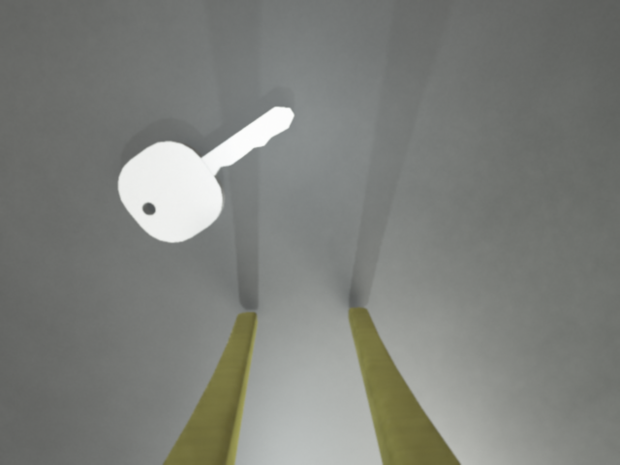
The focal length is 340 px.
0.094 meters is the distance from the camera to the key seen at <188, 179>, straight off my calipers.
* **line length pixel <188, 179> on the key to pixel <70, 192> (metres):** 0.036
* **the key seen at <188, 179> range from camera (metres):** 0.094
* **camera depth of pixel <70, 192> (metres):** 0.098
